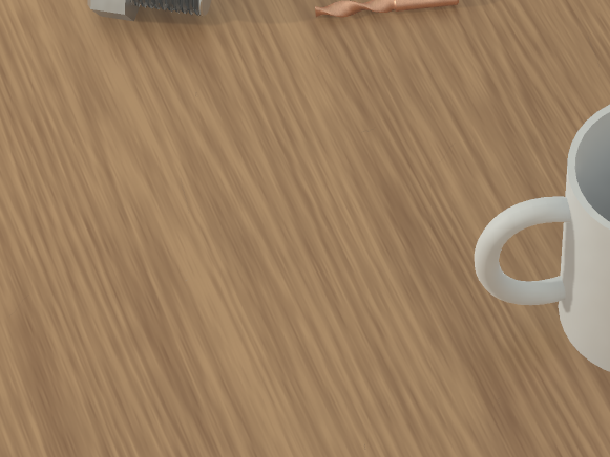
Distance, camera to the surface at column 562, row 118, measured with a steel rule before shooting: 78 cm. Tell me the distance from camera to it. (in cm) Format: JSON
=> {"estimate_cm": 78}
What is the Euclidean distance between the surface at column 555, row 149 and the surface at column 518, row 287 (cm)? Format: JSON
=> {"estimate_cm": 7.6}
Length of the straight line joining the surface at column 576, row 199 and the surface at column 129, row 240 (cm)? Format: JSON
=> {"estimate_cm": 16.5}
